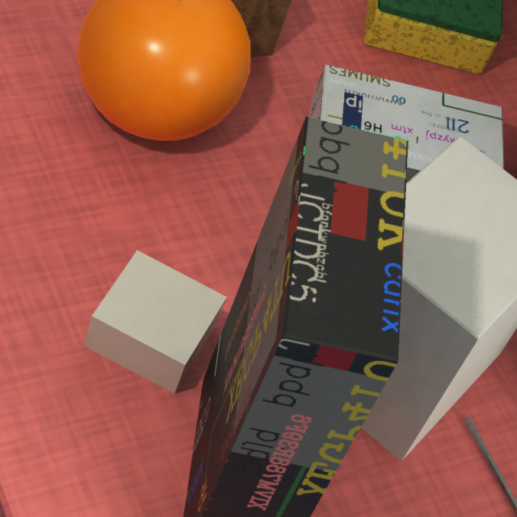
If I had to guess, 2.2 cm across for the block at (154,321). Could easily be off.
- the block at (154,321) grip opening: 4.5 cm.
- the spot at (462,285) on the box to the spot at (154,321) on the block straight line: 12.9 cm.
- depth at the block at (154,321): 61.4 cm.
